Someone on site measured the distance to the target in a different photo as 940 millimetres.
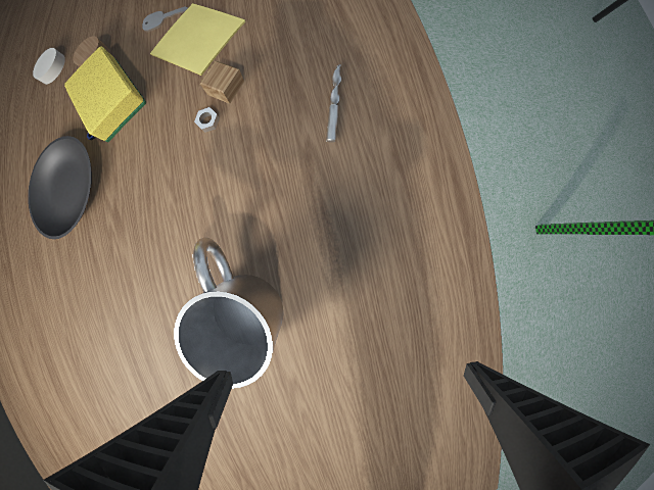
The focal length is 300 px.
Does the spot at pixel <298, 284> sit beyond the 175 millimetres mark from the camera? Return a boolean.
True
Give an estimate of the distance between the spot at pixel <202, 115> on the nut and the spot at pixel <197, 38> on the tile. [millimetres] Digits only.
98
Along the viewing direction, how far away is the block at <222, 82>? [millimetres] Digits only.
228
